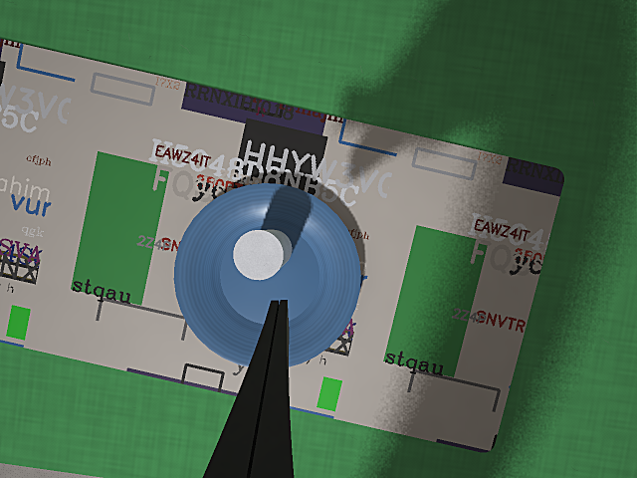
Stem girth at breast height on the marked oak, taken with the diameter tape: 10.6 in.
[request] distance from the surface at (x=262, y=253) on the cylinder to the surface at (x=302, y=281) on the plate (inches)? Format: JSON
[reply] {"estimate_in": 2.4}
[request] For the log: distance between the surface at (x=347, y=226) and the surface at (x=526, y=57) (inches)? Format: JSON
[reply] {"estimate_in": 7.7}
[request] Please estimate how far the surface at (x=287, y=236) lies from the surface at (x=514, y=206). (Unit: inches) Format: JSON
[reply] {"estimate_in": 7.2}
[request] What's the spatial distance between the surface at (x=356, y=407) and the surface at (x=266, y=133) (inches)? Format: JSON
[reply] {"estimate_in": 9.3}
